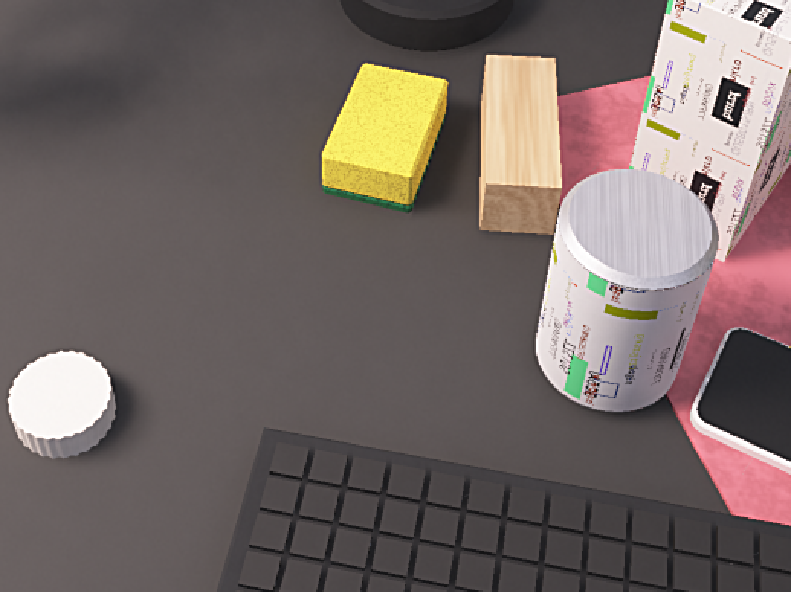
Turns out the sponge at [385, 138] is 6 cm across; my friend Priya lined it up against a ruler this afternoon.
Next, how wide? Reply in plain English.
From what you told me, 6 cm.

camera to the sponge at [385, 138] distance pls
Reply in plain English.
The depth is 73.6 cm.

